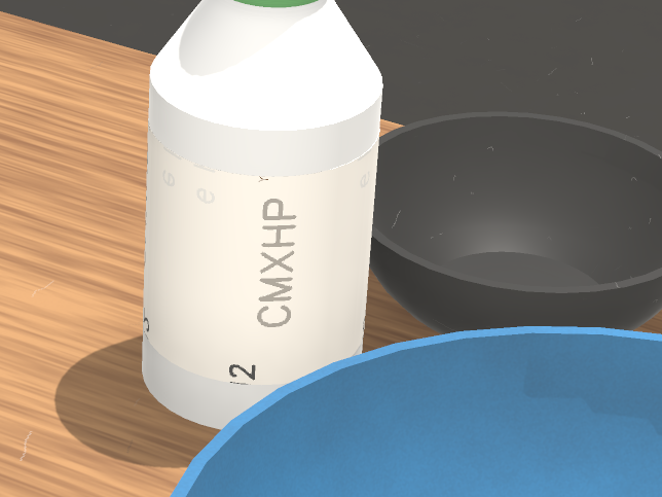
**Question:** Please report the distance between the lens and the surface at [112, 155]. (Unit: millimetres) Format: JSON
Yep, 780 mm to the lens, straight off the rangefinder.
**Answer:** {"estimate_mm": 780}

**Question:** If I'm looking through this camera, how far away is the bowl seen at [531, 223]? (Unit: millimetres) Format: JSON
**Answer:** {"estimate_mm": 737}

